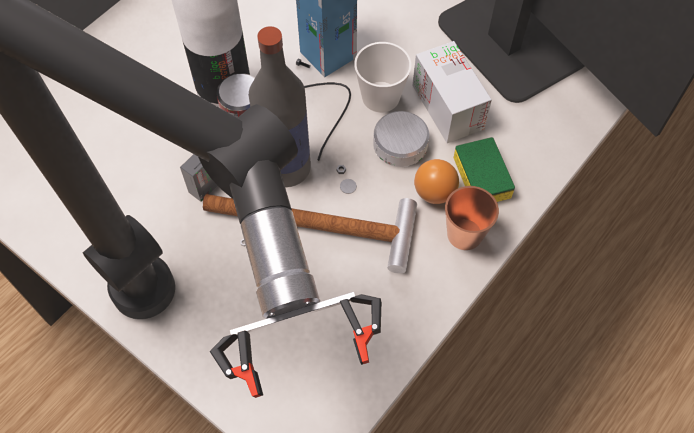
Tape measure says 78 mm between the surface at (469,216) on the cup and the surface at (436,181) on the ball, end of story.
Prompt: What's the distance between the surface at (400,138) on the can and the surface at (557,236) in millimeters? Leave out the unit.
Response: 842

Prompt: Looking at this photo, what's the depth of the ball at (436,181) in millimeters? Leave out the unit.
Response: 1157

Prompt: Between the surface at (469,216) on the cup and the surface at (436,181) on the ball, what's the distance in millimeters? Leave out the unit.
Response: 78

